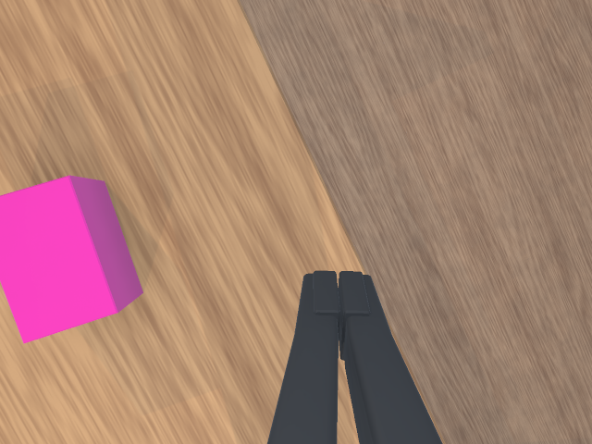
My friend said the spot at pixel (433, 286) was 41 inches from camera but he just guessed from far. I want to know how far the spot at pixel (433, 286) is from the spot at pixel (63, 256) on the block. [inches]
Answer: 39.8 inches
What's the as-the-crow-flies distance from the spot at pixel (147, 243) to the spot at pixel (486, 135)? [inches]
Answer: 41.4 inches
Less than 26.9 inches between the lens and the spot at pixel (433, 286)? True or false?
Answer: false
